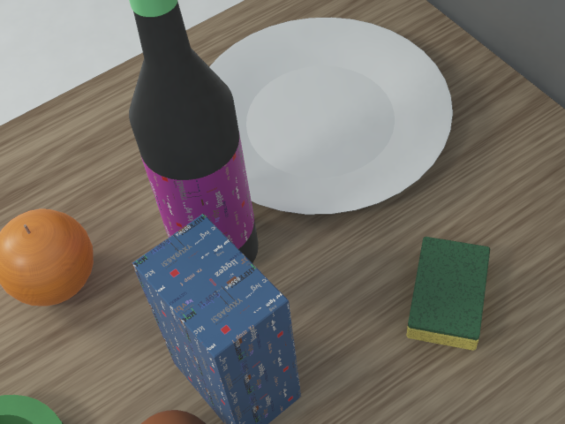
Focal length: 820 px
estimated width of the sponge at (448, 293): 6 cm.
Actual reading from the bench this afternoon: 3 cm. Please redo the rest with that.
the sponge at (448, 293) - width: 3 cm.
